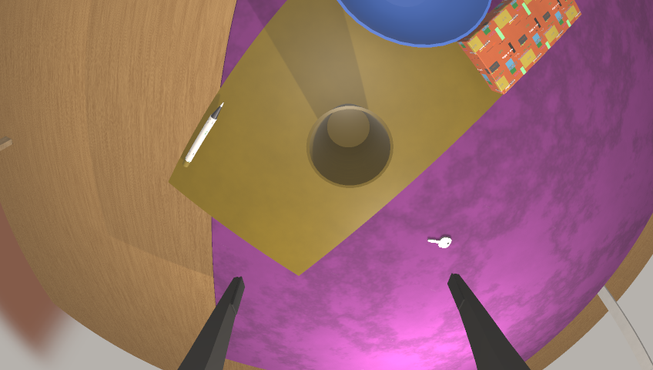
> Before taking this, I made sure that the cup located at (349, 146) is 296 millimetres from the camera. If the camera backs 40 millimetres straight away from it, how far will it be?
336 millimetres
